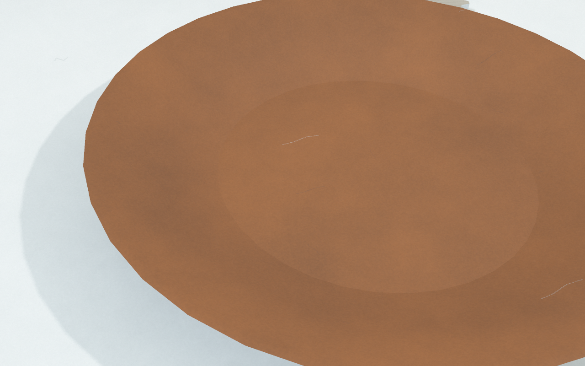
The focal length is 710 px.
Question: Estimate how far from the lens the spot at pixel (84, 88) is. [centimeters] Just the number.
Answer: 30.8

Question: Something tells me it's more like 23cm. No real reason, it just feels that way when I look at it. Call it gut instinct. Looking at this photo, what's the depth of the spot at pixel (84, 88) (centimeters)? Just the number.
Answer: 30.8

